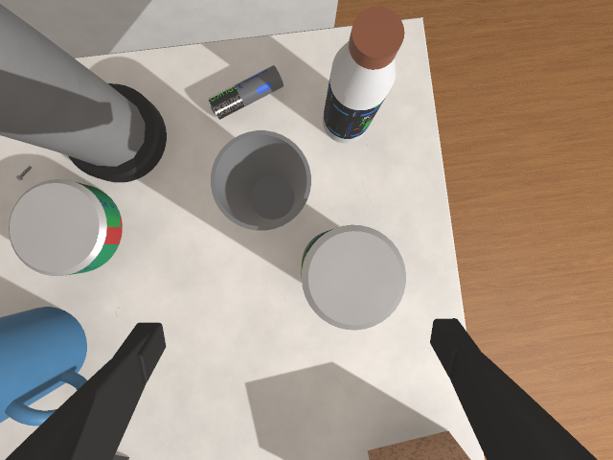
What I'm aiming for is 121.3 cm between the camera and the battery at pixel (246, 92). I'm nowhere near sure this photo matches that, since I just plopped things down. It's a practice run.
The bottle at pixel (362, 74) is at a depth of 21.3 cm.
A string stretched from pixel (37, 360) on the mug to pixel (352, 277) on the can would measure 25.6 cm.
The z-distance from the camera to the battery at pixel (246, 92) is 31.6 cm.
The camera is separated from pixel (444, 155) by 107.9 cm.
